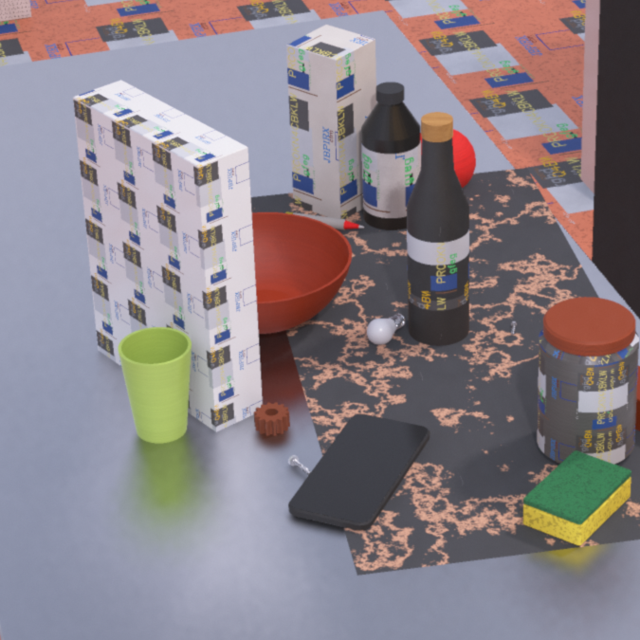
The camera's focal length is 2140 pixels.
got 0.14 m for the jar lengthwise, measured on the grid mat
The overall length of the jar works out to 0.14 m.
